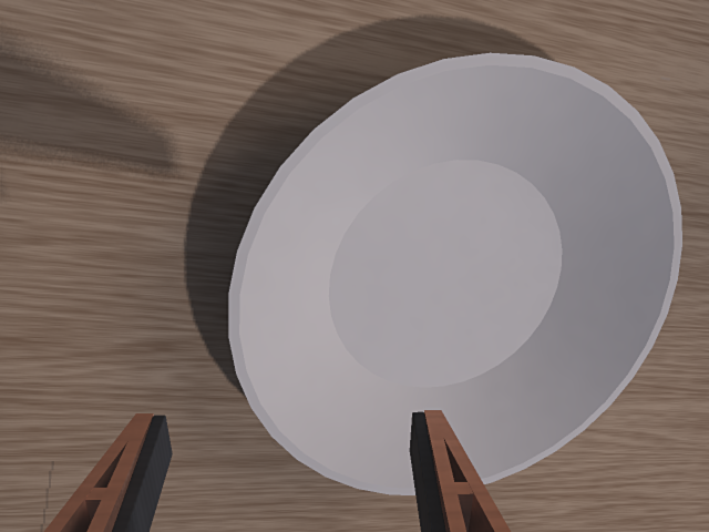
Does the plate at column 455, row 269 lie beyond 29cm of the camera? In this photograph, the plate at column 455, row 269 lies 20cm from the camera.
No
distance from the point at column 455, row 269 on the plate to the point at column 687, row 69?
9.6cm
